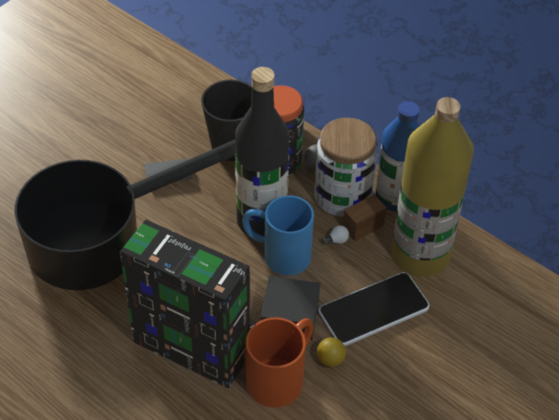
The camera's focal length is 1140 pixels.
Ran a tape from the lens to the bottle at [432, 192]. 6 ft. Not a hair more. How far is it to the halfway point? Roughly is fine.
3 ft
